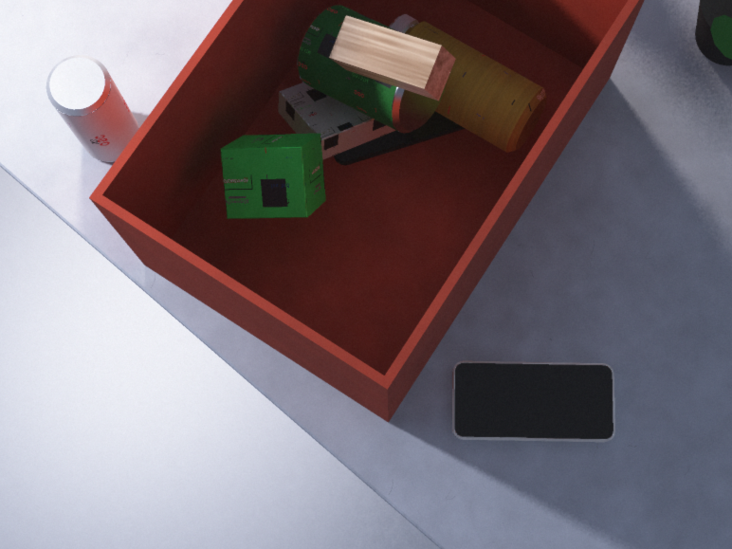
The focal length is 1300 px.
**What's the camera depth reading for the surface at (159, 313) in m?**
The surface at (159, 313) has a depth from the camera of 2.061 meters.

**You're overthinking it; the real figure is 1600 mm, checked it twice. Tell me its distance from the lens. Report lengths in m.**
The distance from the camera to the surface at (159, 313) is 1.6 meters.

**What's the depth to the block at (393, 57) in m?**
The depth of the block at (393, 57) is 0.78 meters.

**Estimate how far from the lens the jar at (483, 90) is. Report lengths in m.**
The jar at (483, 90) sits 0.855 meters from the camera.

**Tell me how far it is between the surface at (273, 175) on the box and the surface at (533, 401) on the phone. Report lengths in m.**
In the real scene, the surface at (273, 175) on the box and the surface at (533, 401) on the phone are separated by 0.233 meters, point to point.

